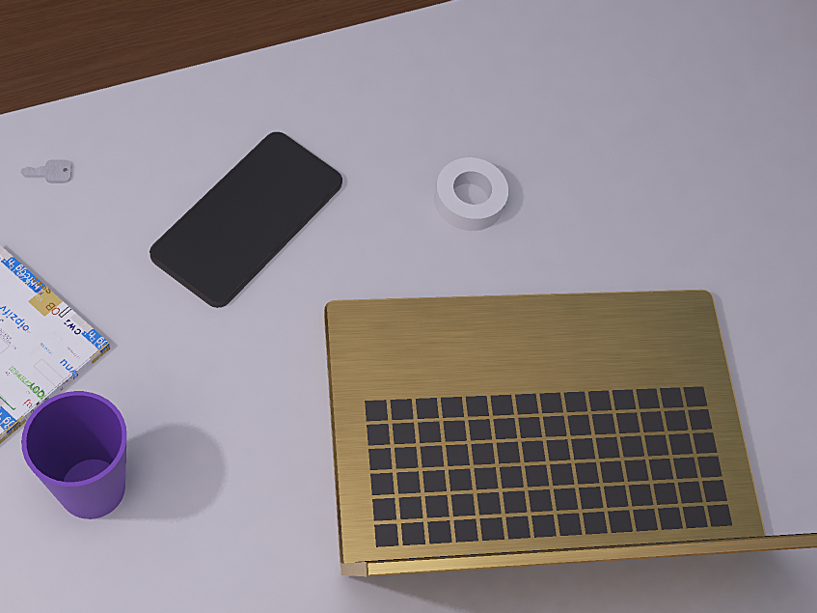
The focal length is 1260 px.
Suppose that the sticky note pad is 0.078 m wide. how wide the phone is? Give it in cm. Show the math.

Distance ≈ 99.5 cm
Edge pixels: (214, 185), (279, 250)
Size in the image = √((279 - 214)² + (250 - 185)²) = 92 px
Physical size = distance × size in the image / focal length = 99.5 × 92 / 1260 = 7.3 cm
